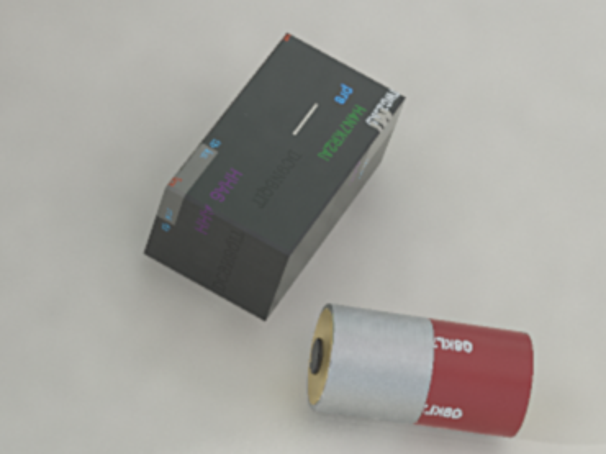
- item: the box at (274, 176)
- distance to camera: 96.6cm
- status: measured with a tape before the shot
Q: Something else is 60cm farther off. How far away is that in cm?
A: 156.6cm
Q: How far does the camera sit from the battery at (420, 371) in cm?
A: 94.1cm
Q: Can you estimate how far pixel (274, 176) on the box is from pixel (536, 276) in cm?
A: 8cm
